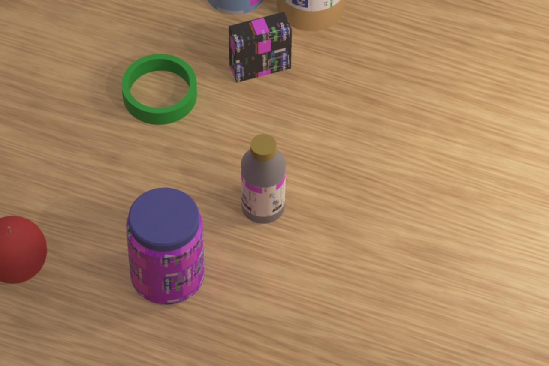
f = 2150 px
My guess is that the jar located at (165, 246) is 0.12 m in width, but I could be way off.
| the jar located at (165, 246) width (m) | 0.08 |
